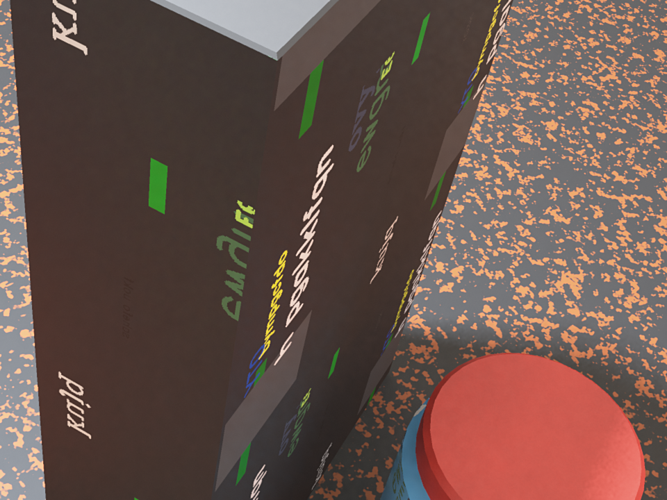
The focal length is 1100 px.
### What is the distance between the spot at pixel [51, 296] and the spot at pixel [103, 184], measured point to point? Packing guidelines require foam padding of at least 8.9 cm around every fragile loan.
Approximately 5 cm

